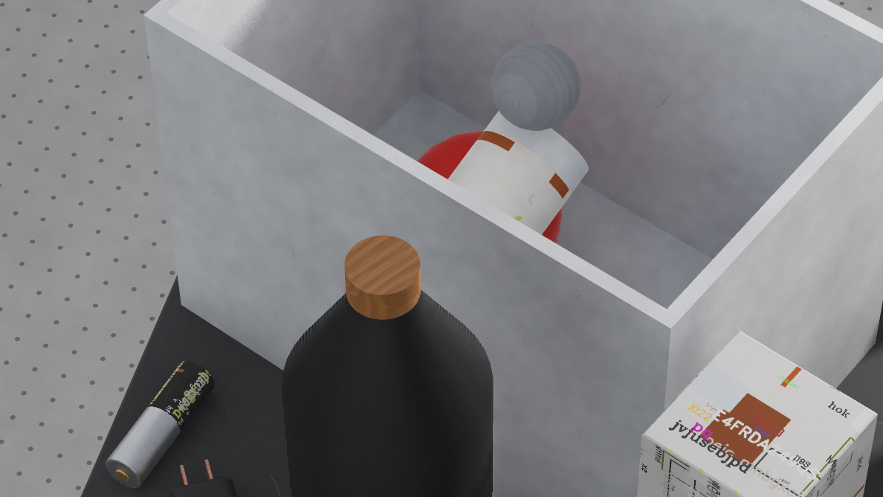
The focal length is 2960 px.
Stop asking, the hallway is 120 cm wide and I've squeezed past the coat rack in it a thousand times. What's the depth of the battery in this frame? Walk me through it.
True size: about 2.1 cm
Opposite edges: (143, 411), (176, 436)
Size in pixels = sqrt((176 - 143)^2 + (436 - 411)^2) = 41 px
Distance = focal length * true size / size in pixels = 2960 * 2.1 / 41 = 151.6 cm
